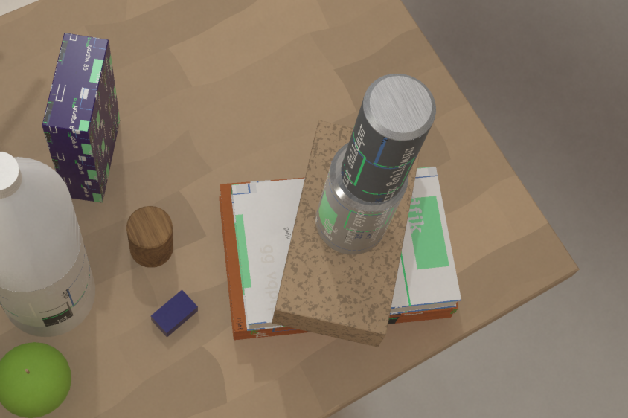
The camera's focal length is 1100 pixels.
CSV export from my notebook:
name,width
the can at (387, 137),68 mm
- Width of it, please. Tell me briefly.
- The width of the can at (387, 137) is 68 mm.
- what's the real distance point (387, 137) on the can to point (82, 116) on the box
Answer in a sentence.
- Measured point to point, point (387, 137) on the can and point (82, 116) on the box are 417 mm apart.
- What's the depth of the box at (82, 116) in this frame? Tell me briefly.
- The depth of the box at (82, 116) is 1268 mm.
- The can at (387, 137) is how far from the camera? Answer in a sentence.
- The distance between the lens and the can at (387, 137) is 1035 mm.
